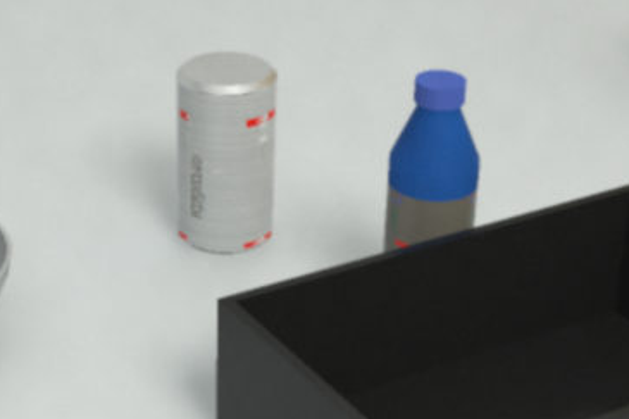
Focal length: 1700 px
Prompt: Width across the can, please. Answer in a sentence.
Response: Width-wise, the can comes in at 6.4 centimetres.

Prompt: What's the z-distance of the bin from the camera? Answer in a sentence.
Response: Relative to the camera, the bin sits at a depth of 100.5 centimetres.

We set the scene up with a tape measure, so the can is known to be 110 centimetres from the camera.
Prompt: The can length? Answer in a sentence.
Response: Along its longest axis, the can measures 13.2 centimetres.

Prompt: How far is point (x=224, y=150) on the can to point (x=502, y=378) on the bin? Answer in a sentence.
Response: The straight-line distance between point (x=224, y=150) on the can and point (x=502, y=378) on the bin is 23.4 centimetres.

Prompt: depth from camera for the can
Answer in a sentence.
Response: Seen from the camera, the can lies at a depth of 110 centimetres.

